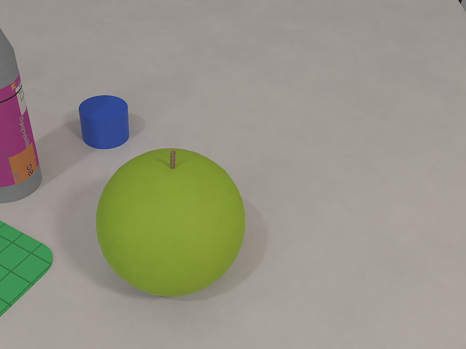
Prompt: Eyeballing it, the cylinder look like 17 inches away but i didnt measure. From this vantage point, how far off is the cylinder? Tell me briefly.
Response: Approximately 13.6 inches.

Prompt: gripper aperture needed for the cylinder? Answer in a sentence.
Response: It's about 1.5 inches across.

